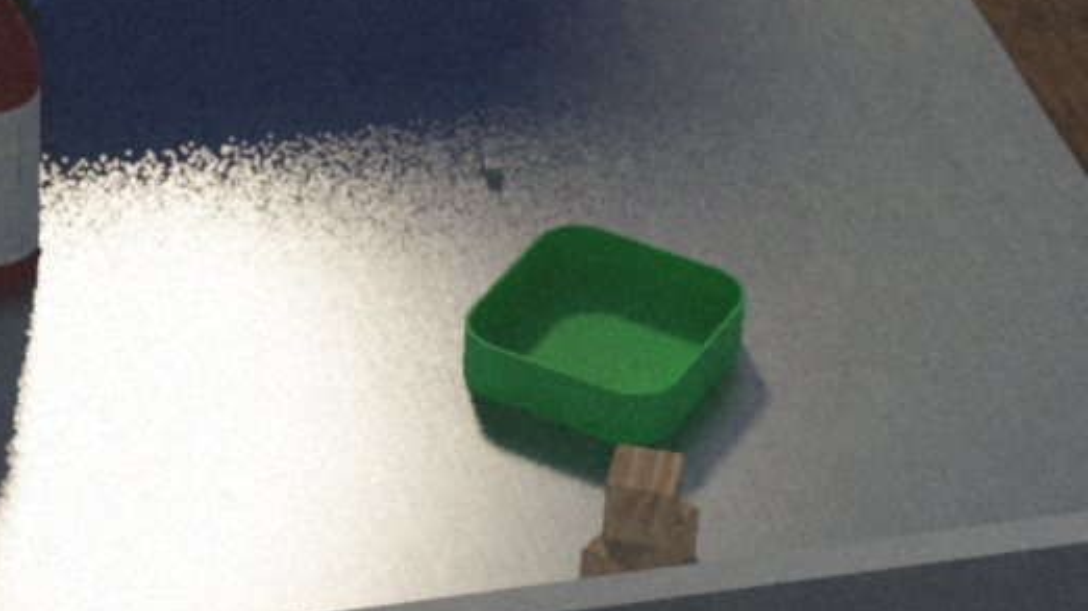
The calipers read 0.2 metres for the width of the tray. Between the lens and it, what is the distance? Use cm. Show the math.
Physical size: about 20.0 cm (as stated)
Endpoints: (484, 292), (719, 373)
Apparent size = sqrt((719 - 484)^2 + (373 - 292)^2) = 249 px
Focal length: about 4590 px
Depth = focal length * physical size / apparent size = 4590 * 20.0 / 249 = 368.7 cm
